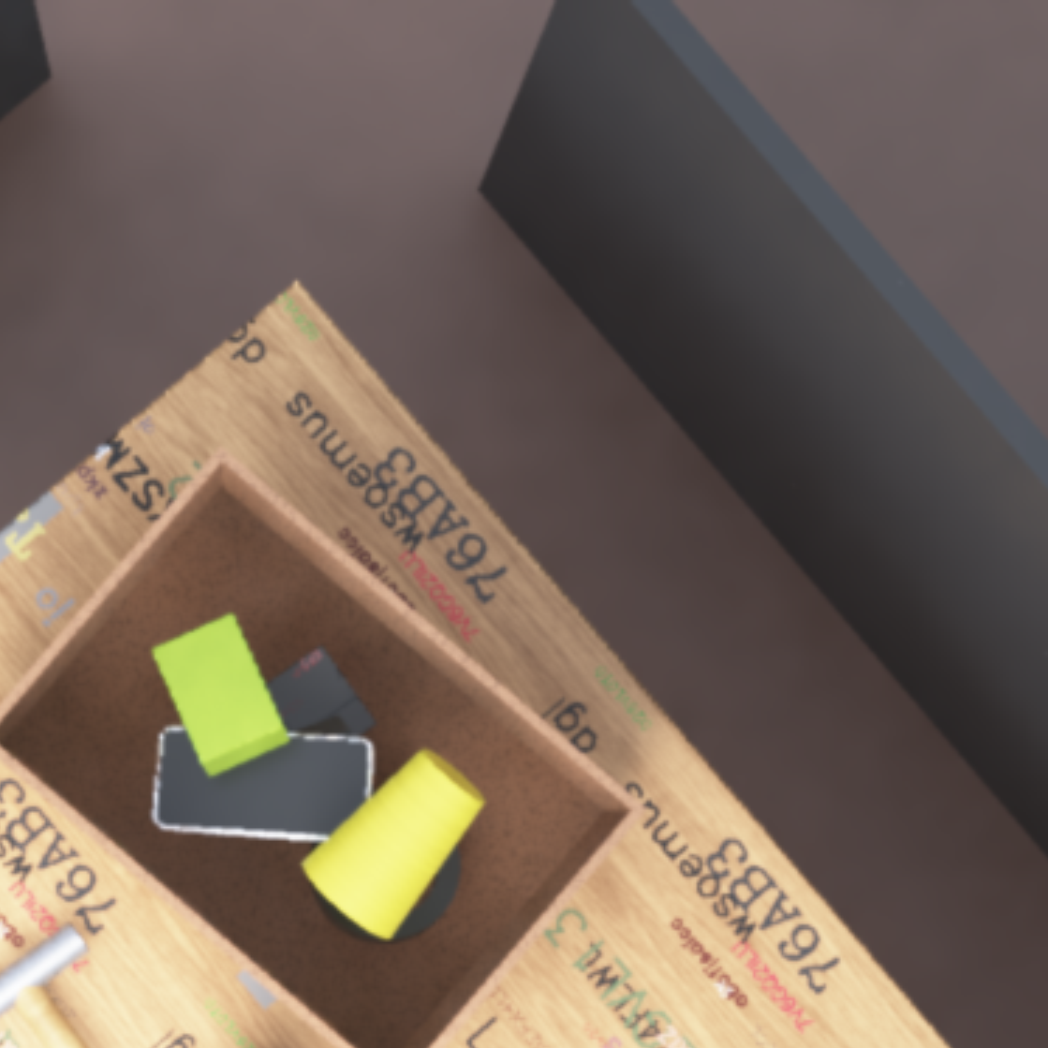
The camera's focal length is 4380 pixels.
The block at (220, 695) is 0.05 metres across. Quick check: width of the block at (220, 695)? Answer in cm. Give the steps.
Actual span: about 5.0 cm (your figure)
There's nothing to calculate: the width is 5.0 cm.
